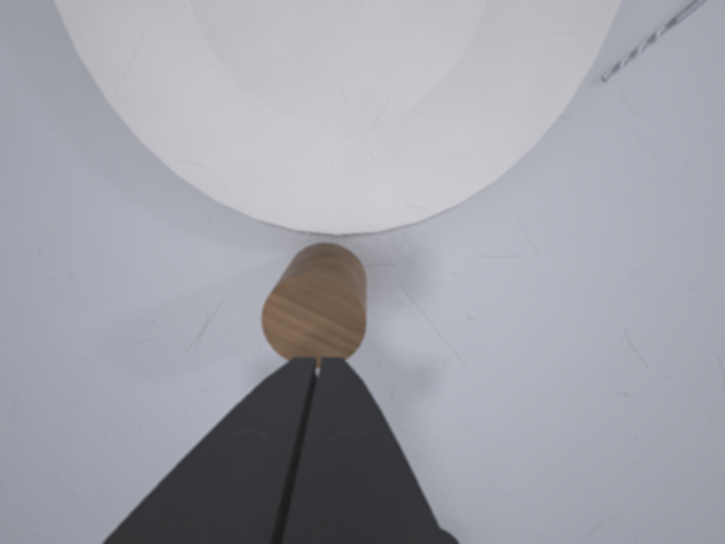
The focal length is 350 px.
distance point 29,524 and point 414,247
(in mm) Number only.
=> 364
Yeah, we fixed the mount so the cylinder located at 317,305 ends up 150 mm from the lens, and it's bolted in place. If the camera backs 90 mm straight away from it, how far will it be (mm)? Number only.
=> 240
